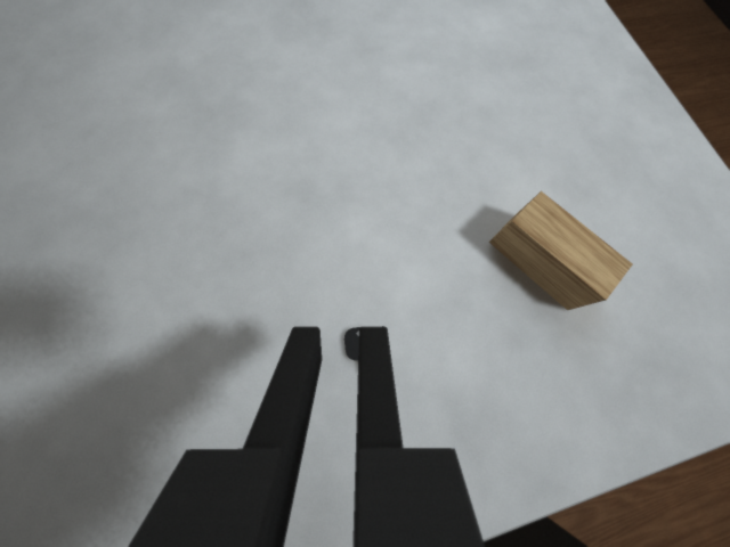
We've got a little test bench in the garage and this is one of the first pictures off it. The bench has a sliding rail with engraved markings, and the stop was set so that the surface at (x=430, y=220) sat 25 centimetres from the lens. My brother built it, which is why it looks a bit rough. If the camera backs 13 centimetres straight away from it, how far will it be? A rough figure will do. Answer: 38 centimetres
